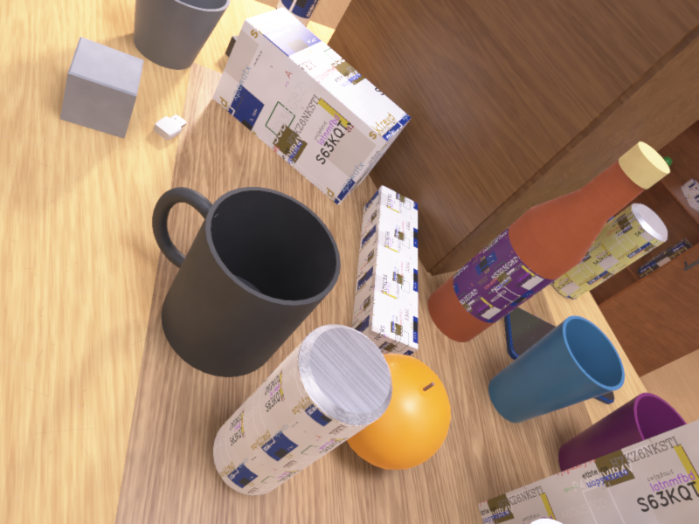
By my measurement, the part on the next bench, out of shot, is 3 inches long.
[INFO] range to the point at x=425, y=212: 21 inches.
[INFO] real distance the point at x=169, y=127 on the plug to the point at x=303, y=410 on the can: 13 inches.
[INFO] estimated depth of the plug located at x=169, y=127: 18 inches.
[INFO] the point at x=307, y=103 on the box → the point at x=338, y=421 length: 13 inches.
